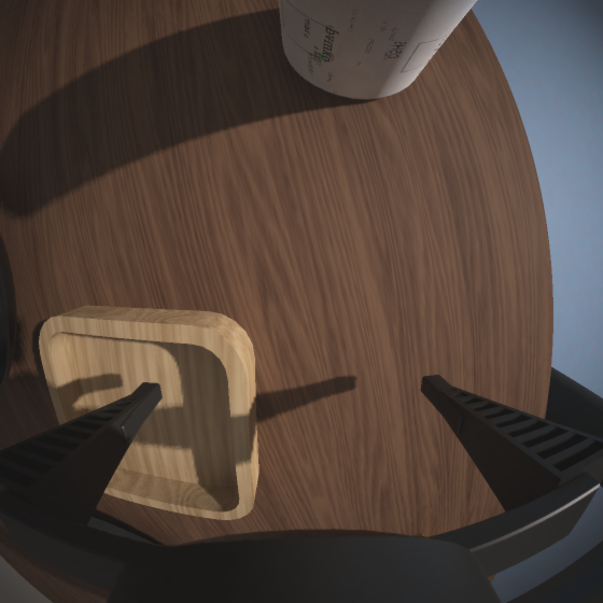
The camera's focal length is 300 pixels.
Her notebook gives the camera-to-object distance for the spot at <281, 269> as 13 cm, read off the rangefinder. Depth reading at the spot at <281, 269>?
13 cm.
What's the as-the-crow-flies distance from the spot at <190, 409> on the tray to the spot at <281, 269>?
8.5 cm.
